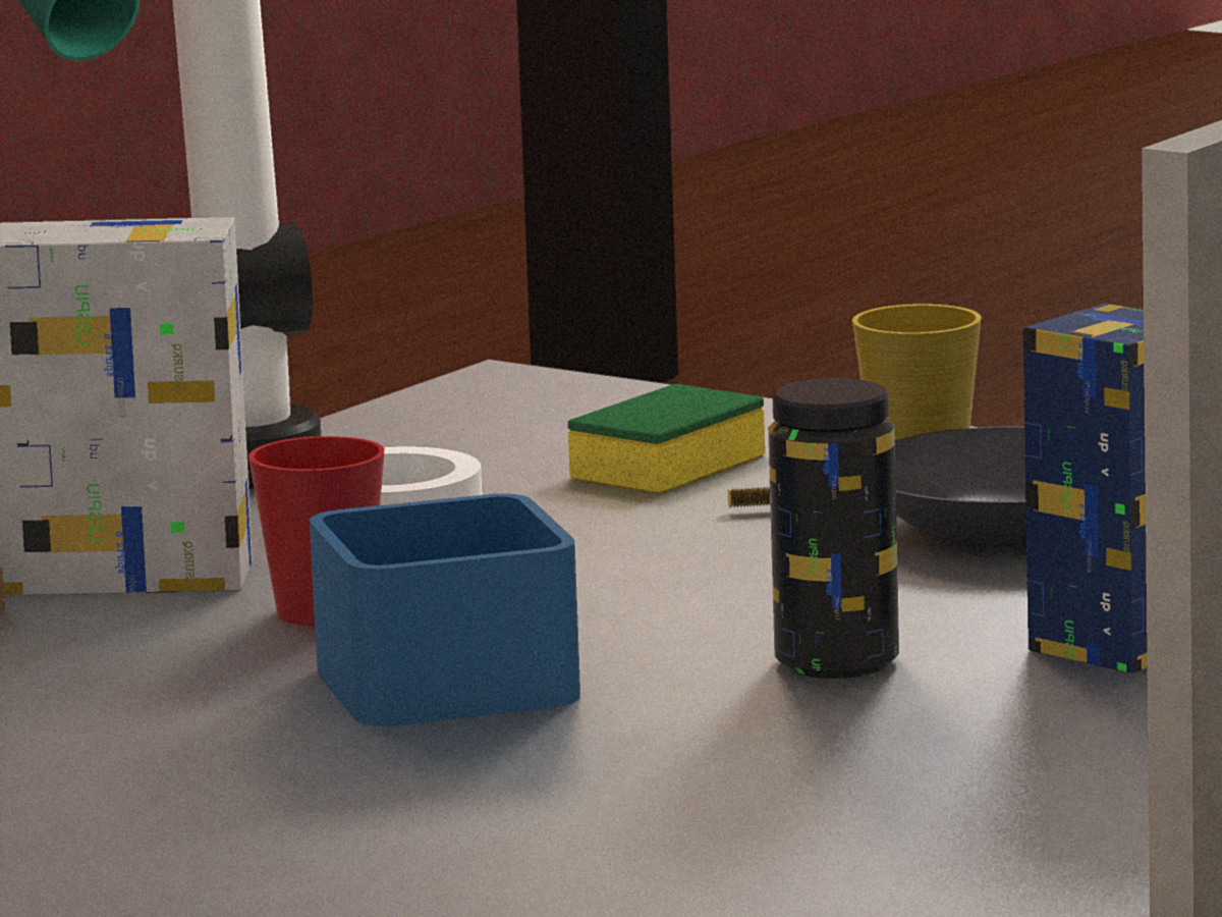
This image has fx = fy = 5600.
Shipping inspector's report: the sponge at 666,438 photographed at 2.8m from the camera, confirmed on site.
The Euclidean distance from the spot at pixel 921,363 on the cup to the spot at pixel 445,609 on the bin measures 0.42m.
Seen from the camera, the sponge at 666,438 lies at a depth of 2.8m.
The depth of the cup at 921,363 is 2.77m.
